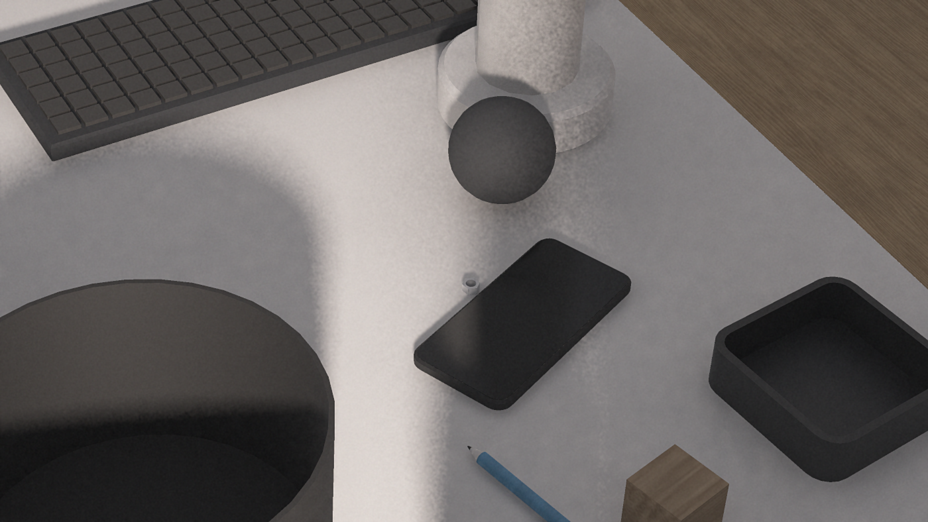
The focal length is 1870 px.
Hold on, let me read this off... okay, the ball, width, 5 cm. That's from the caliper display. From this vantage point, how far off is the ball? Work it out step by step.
True span = 5.0 cm (your figure)
Edges: (448, 150), (555, 150)
Span in pixels = 555 − 448 = 107 px
Distance = focal length × true span / span in pixels = 1870 × 5.0 / 107 = 87.4 cm
